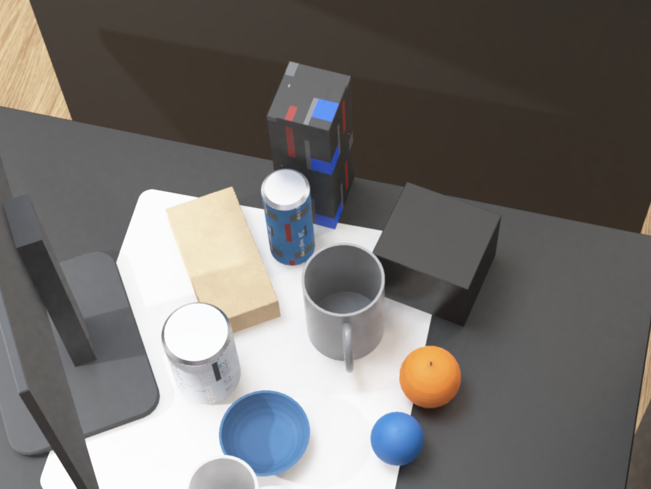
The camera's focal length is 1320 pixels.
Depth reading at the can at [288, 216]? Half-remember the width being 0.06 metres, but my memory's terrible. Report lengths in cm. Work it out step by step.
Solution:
Physical size: about 5.1 cm
Endpoints: (265, 219), (311, 215)
Apparent size = sqrt((311 - 265)^2 + (219 - 215)^2) = 46 px
Distance = focal length * physical size / apparent size = 1320 * 5.1 / 46 = 146.3 cm
